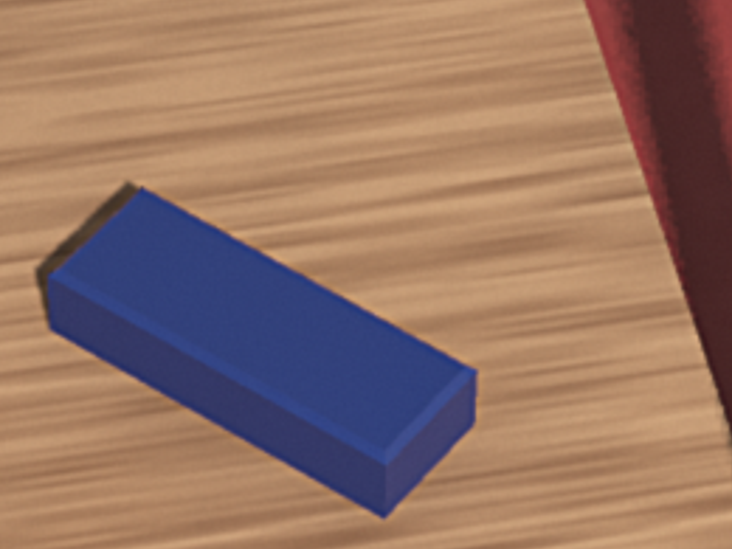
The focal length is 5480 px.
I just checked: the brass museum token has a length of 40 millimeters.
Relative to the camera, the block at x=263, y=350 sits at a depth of 798 millimeters.
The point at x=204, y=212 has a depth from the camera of 836 millimeters.
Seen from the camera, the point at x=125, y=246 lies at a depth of 811 millimeters.
